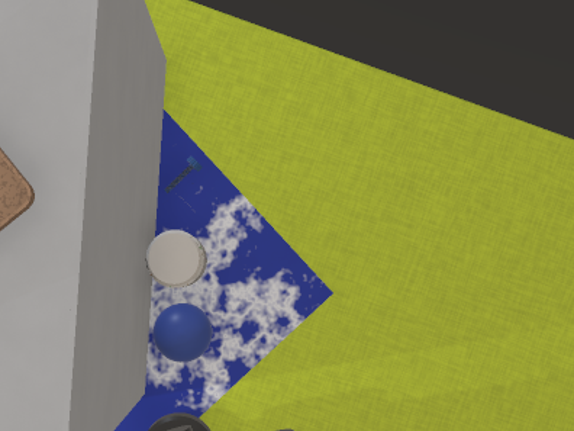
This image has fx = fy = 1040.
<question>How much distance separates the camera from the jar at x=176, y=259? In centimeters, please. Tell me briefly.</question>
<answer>Around 109.5 centimeters.</answer>
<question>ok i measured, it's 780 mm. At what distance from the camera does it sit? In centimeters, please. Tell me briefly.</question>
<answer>That's given as 78 centimeters.</answer>
